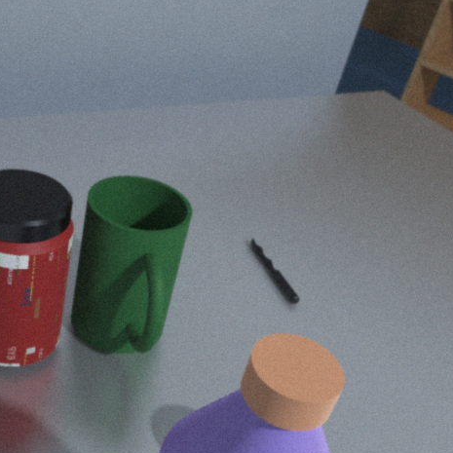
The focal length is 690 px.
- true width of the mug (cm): 6.4
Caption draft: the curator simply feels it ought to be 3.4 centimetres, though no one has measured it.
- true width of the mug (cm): 6.4
